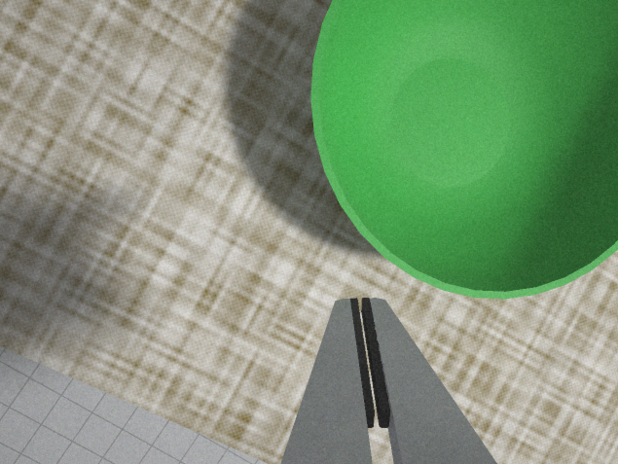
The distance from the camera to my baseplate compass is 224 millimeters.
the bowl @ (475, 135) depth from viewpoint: 219 millimeters
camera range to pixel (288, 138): 210 millimeters
